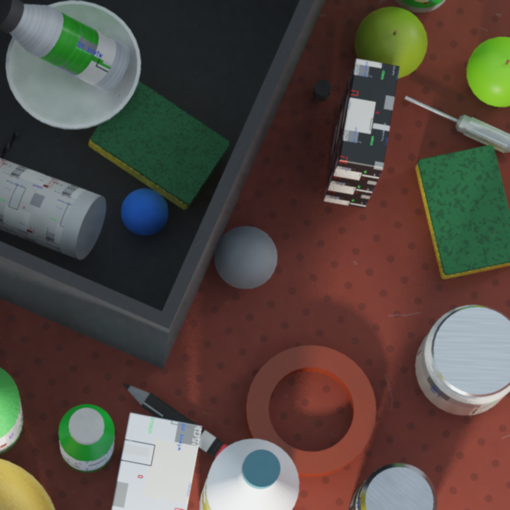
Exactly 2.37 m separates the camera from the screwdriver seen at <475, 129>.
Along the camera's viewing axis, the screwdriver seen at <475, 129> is 2.37 m out.
